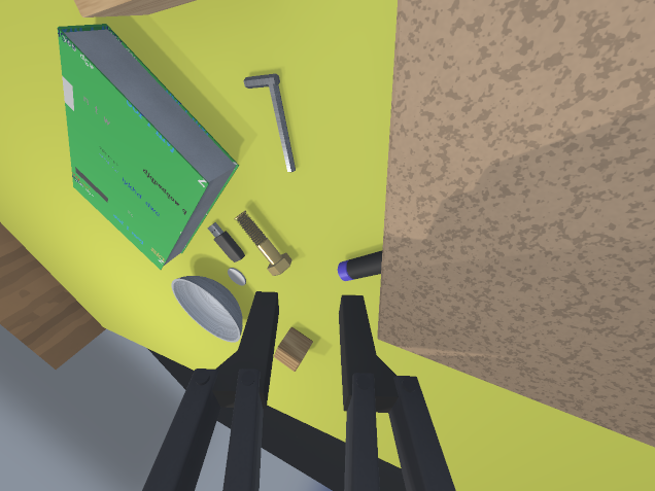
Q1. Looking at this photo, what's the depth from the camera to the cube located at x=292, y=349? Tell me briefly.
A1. I'd estimate 305 millimetres.

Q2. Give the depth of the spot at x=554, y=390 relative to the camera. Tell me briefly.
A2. I'd estimate 71 millimetres.

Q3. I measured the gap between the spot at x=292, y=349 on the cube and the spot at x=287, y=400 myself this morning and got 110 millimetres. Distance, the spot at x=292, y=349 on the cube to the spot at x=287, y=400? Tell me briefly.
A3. 110 millimetres

